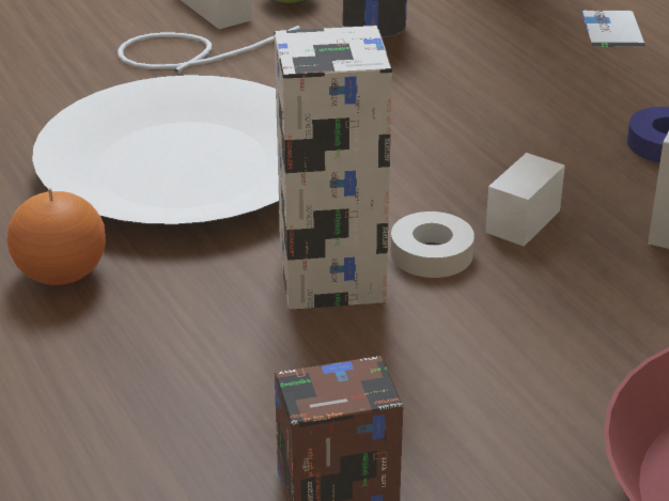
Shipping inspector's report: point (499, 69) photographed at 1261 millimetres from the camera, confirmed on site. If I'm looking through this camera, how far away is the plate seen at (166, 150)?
1136 millimetres
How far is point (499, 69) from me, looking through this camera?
1261 millimetres
